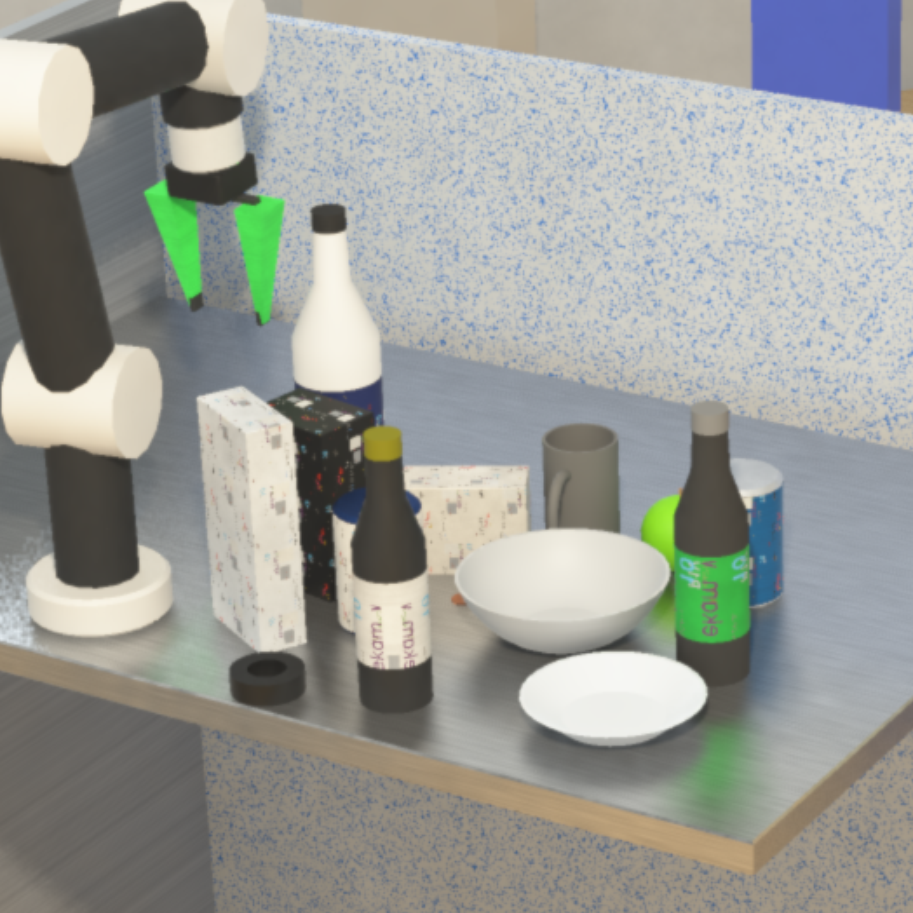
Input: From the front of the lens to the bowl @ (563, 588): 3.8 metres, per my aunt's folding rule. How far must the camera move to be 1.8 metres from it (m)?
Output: 2 metres
